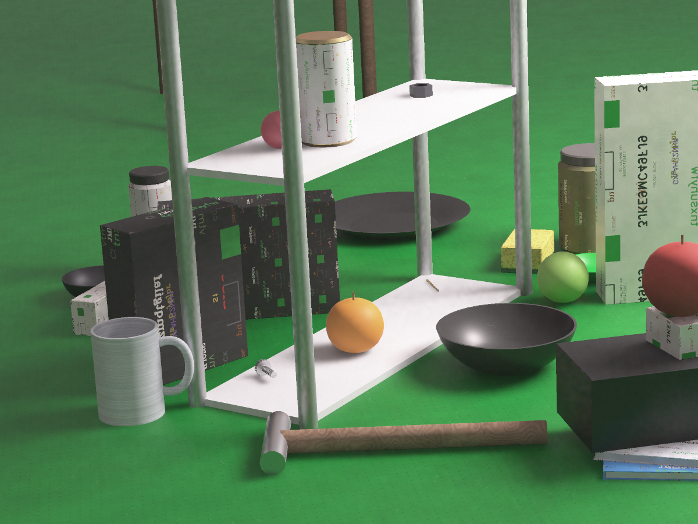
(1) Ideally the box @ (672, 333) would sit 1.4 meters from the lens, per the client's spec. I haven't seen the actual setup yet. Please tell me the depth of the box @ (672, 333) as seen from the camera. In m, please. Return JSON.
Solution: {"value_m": 1.81}
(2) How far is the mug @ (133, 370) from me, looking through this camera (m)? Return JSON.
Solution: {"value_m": 1.95}
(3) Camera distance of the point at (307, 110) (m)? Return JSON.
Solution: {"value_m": 1.98}
